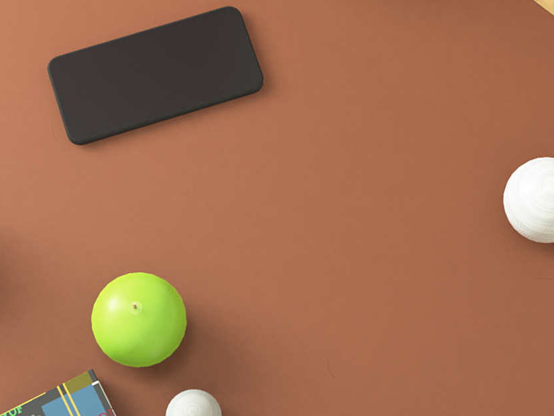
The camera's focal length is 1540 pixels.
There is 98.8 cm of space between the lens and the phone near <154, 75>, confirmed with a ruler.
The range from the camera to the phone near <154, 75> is 98.8 cm.
